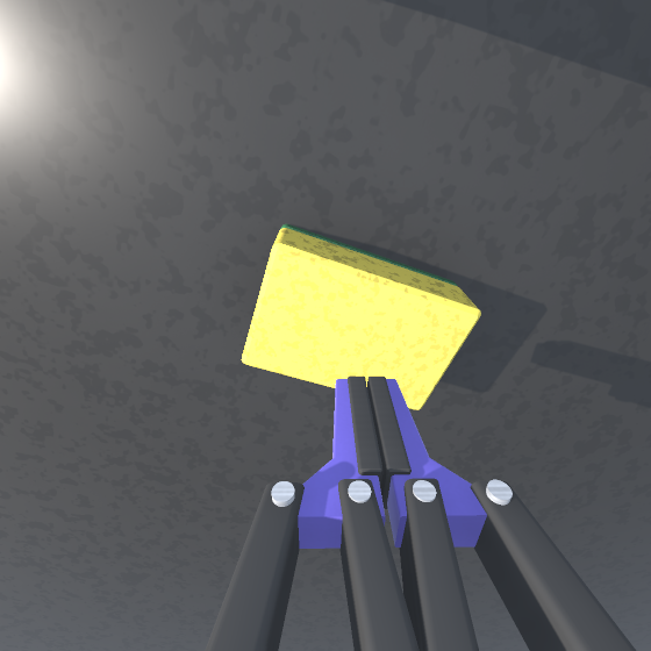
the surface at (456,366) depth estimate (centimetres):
19
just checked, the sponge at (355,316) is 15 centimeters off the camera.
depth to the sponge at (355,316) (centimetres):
15
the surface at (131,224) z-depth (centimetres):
16.6
